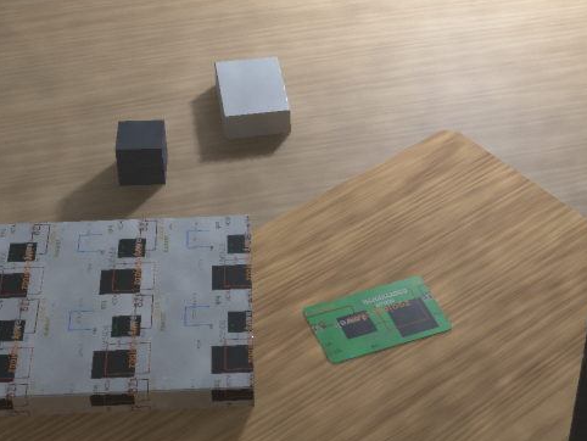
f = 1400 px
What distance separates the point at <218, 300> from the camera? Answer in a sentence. The camera sees the point at <218, 300> at a depth of 36.1 inches.
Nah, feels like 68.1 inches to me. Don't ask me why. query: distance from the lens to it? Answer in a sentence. The depth of the point at <218, 300> is 36.1 inches.
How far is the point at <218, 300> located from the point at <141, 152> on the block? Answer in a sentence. From the point at <141, 152> on the block to the point at <218, 300> it is 6 inches.
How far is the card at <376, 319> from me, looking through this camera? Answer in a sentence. The z-distance from the camera to the card at <376, 319> is 36.4 inches.
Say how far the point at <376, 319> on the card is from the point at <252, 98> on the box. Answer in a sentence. A string stretched from the point at <376, 319> on the card to the point at <252, 98> on the box would measure 9.3 inches.
